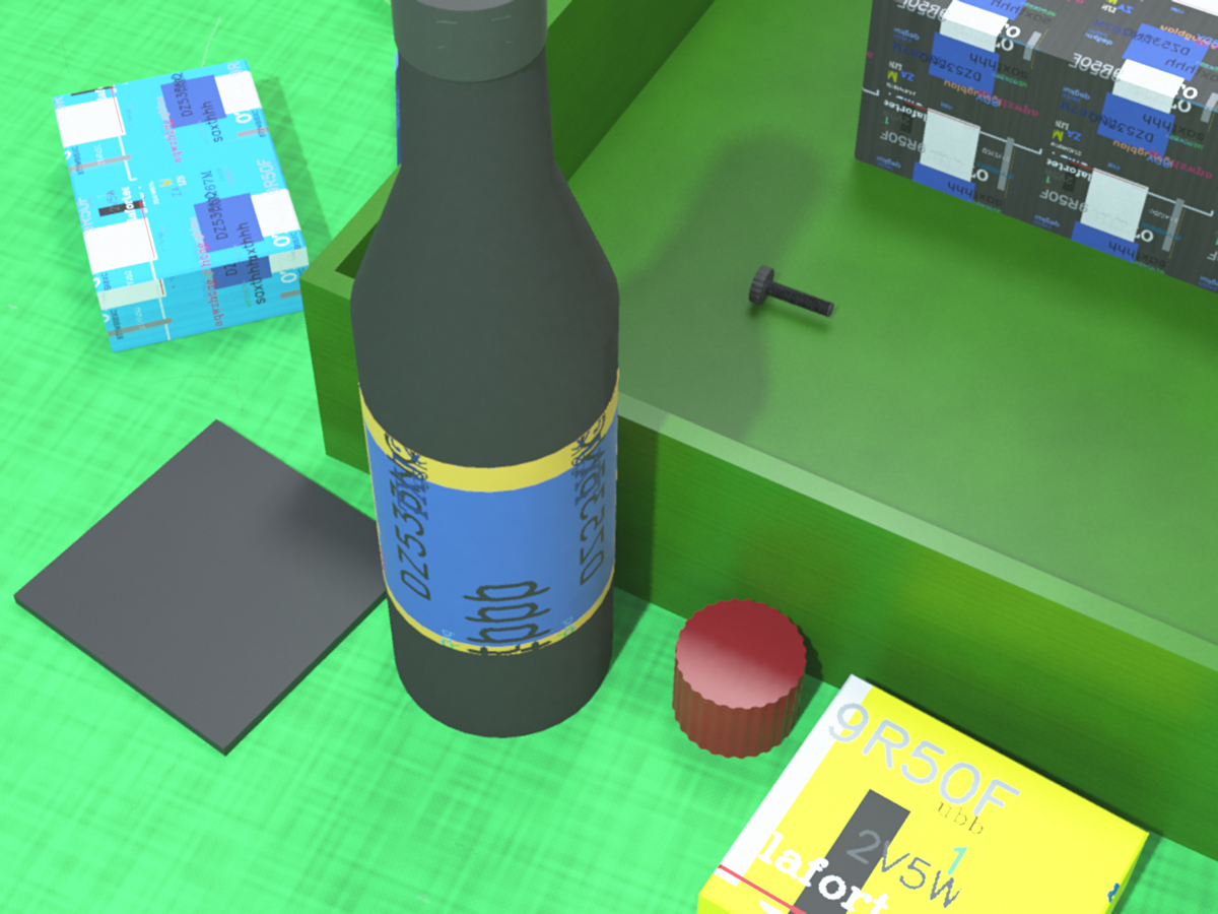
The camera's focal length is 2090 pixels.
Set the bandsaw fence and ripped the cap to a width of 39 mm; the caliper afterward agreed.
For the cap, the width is 39 mm.
